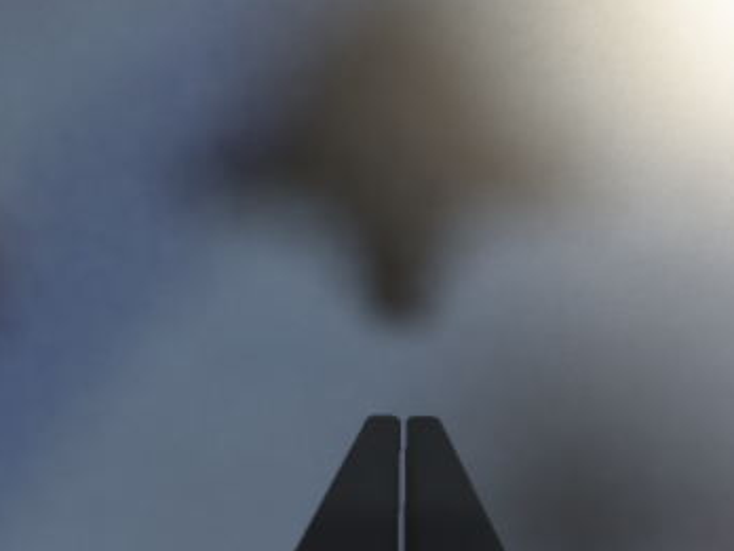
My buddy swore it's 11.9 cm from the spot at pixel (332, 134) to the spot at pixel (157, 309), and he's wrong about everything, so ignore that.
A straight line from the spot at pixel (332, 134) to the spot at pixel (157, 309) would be 3.6 cm long.
